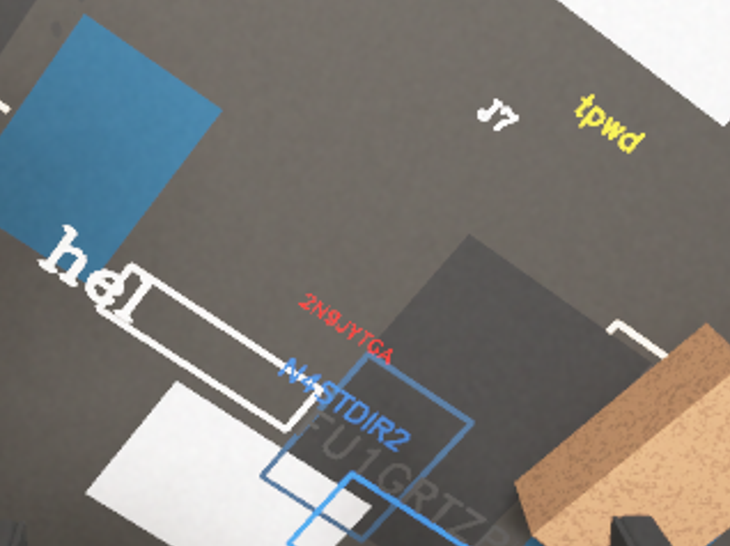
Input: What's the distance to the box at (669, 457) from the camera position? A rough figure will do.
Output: 29 cm.
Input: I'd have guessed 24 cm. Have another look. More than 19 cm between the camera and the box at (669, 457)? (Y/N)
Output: Y.
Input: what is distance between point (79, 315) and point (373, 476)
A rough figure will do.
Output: 9 cm.
